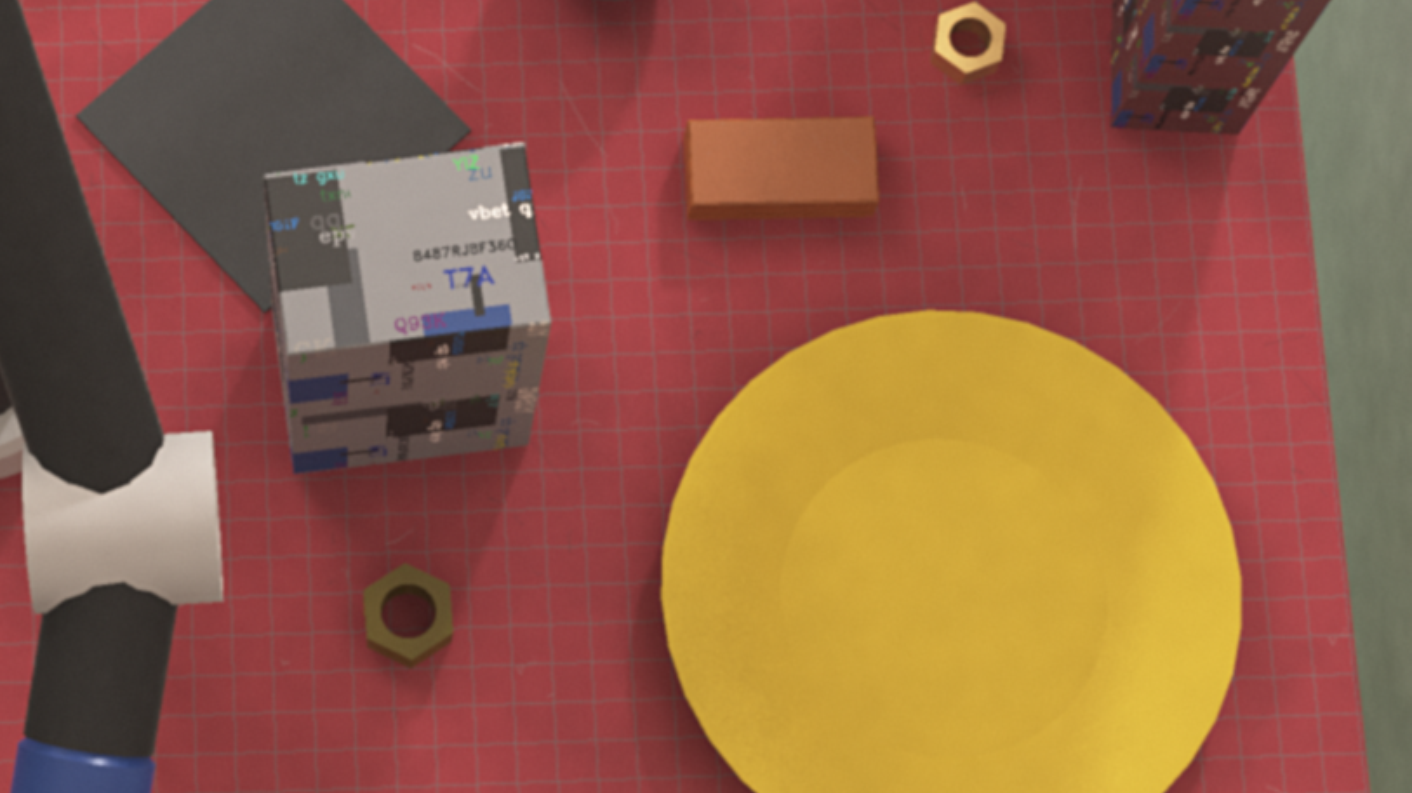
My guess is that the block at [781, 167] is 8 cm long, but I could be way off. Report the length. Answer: 7 cm.
